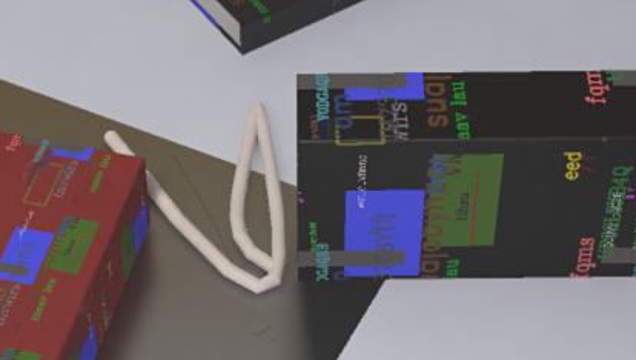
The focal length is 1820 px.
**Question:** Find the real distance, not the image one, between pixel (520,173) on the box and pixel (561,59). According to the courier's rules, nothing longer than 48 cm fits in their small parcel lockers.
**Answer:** about 15.6 cm

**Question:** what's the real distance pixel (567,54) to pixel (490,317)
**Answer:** about 16.8 cm

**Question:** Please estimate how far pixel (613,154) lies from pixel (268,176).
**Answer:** about 16.4 cm

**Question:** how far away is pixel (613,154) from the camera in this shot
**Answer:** about 71.8 cm

